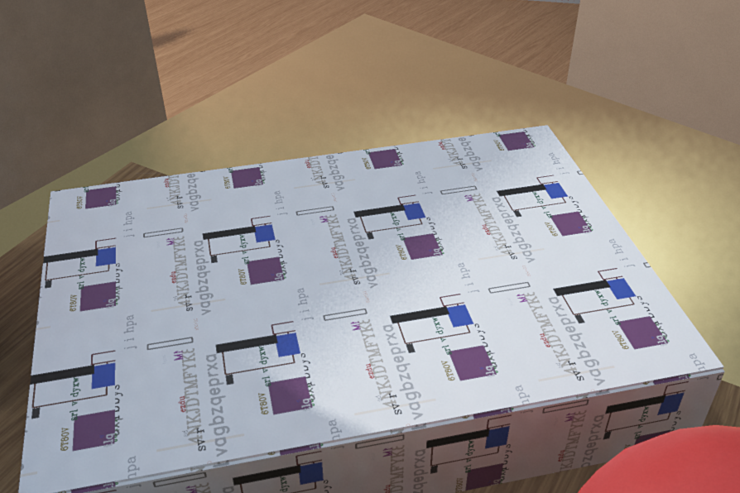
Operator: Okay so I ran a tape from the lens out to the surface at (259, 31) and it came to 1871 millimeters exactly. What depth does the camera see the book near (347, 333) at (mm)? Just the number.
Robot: 184
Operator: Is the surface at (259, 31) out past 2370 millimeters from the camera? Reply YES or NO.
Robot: NO
